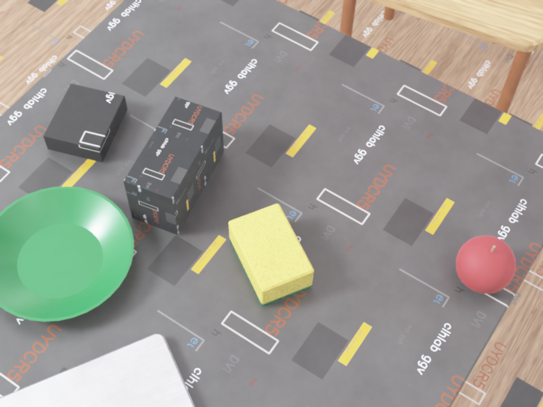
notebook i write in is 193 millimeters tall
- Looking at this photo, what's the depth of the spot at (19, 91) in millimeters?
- approx. 2212 millimeters
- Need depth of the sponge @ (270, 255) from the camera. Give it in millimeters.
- approx. 886 millimeters
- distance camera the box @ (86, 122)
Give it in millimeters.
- approx. 989 millimeters
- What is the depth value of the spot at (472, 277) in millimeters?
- approx. 876 millimeters
